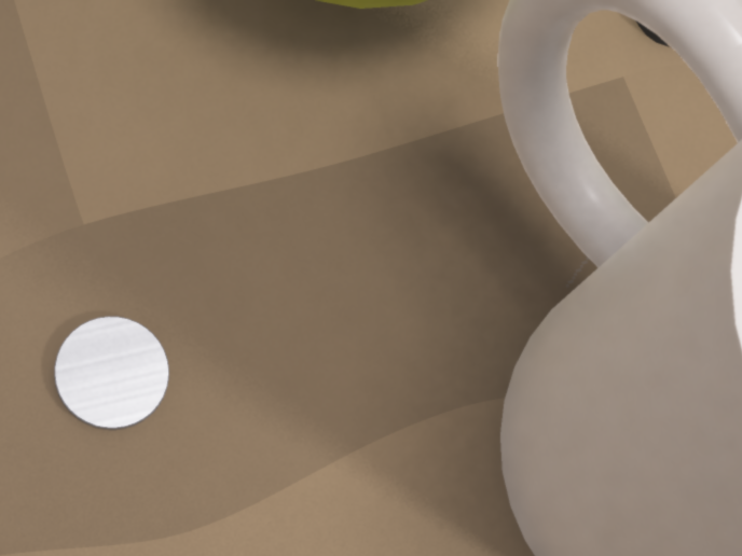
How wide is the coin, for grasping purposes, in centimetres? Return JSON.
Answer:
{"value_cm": 1.8}
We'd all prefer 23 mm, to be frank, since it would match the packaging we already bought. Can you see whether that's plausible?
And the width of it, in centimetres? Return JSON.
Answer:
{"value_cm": 1.8}
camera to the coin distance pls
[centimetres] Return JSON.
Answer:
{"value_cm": 29}
